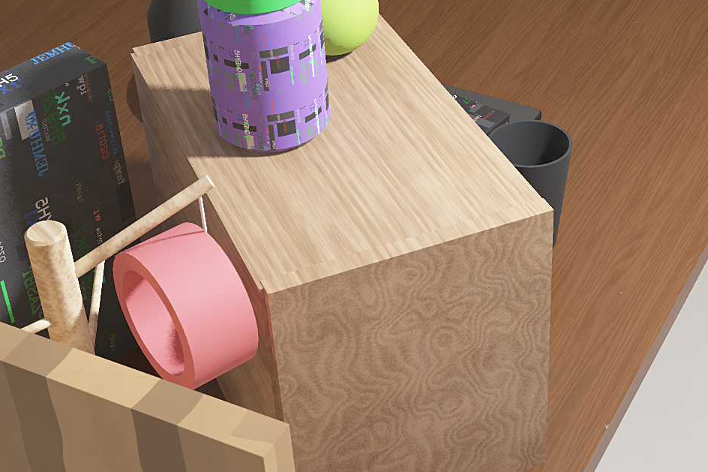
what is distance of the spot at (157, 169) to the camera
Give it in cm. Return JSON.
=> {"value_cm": 118.6}
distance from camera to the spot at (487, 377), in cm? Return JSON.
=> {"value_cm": 101.7}
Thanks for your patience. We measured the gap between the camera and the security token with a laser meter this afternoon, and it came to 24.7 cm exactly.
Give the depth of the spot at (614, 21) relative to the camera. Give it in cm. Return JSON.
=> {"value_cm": 164.4}
